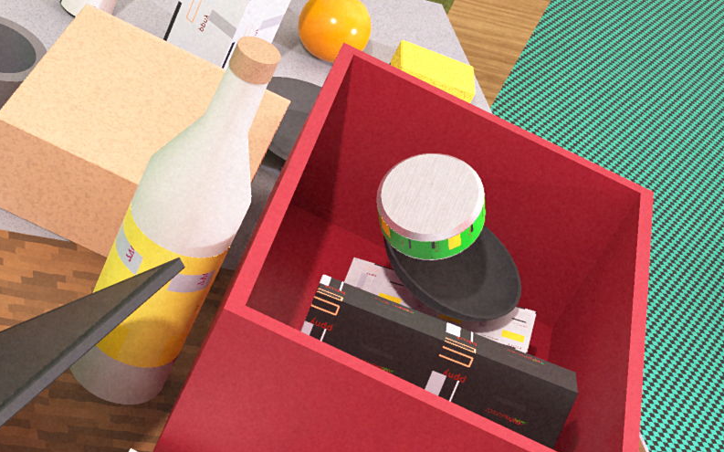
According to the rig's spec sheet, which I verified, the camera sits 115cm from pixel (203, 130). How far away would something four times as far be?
460cm
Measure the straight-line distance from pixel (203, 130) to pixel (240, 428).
22.4cm
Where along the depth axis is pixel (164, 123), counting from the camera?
143.8cm
